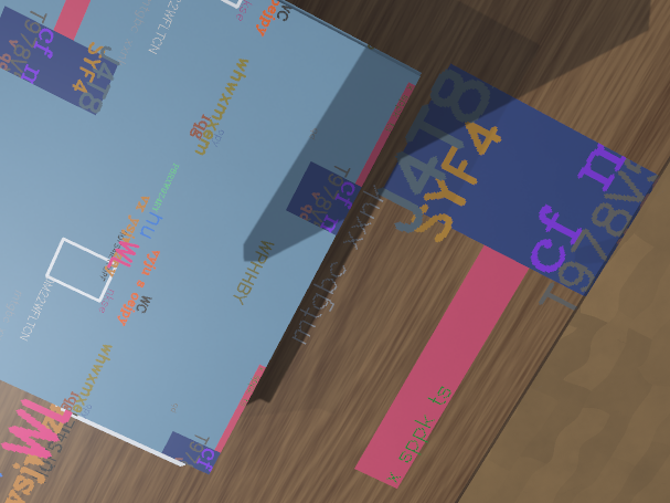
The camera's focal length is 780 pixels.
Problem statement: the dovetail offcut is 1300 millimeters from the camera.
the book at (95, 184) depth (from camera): 206 millimeters
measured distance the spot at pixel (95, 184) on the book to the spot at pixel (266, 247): 49 millimeters
